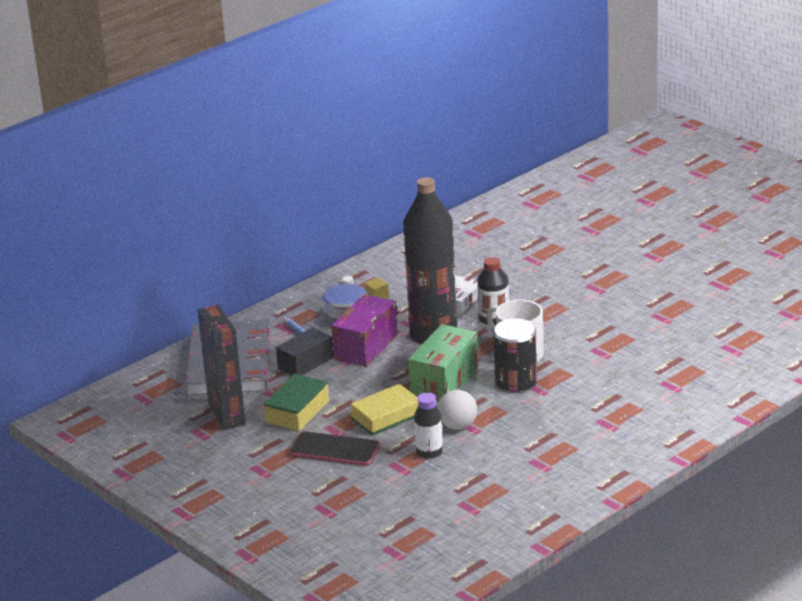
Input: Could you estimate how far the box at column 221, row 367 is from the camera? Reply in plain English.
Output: Along the camera's viewing axis, the box at column 221, row 367 is 3.53 metres out.
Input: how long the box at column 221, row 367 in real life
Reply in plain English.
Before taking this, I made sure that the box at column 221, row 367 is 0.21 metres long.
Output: The longest visible dimension of the box at column 221, row 367 is 0.21 metres.
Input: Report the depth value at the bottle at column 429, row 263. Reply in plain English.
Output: In camera coordinates, the bottle at column 429, row 263 has a depth of 3.64 metres.
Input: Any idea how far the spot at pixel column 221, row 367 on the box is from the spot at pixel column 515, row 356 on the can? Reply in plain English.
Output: Measured in 3D, the distance from the spot at pixel column 221, row 367 on the box to the spot at pixel column 515, row 356 on the can is 0.5 metres.
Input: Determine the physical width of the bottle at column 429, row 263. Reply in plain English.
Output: Edge to edge, the bottle at column 429, row 263 spans 0.09 metres.
